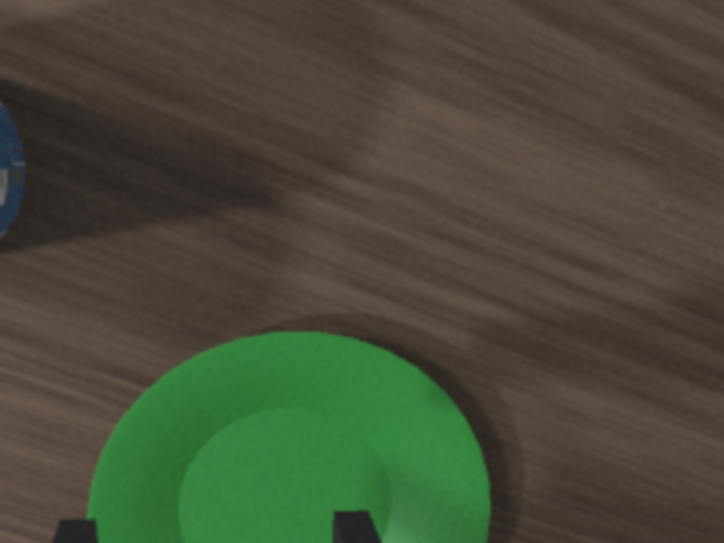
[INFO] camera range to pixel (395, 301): 0.265 metres.
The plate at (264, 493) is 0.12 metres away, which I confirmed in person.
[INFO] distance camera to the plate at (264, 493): 0.12 metres.
